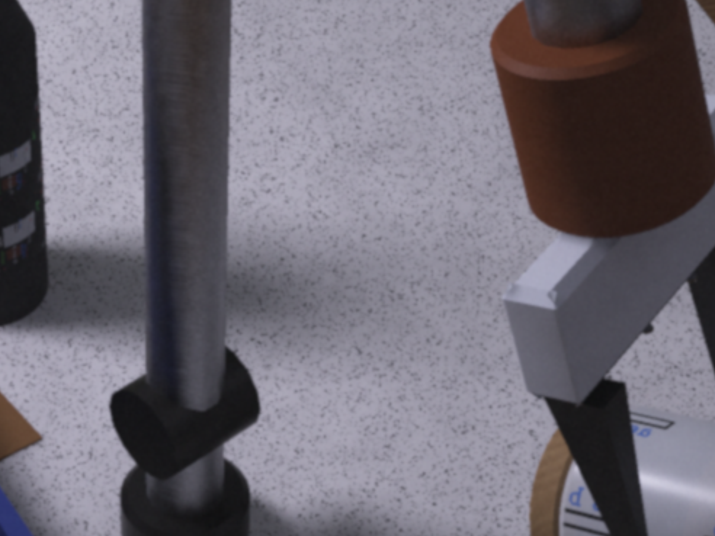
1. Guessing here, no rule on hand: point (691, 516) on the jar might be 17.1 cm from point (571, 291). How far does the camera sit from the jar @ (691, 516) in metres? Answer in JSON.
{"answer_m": 1.013}
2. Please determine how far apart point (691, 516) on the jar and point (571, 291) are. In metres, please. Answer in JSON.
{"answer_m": 0.134}
